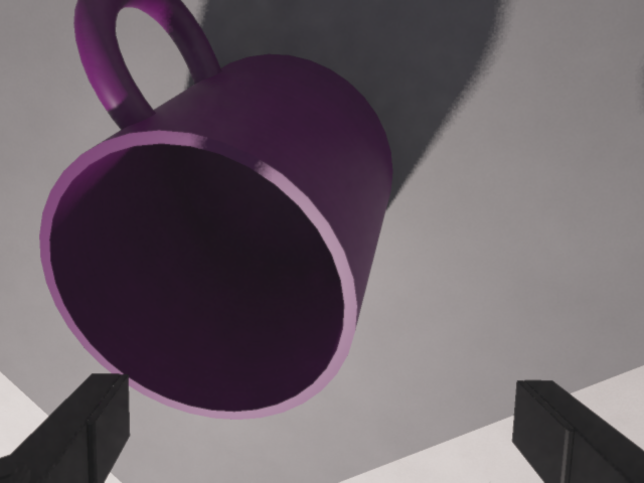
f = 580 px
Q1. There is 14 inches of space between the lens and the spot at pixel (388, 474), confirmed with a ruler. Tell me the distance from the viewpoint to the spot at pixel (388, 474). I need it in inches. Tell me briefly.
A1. The camera sees the spot at pixel (388, 474) at a depth of 14 inches.

